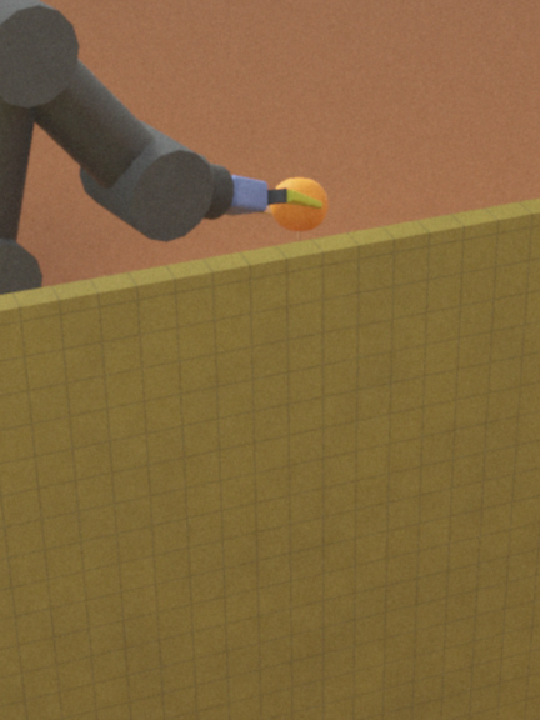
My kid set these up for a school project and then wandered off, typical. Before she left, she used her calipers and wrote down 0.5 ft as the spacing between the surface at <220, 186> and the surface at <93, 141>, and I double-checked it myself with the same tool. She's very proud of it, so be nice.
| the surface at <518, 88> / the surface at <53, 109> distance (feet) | 9.2 |
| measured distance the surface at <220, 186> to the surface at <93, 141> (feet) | 0.5 |
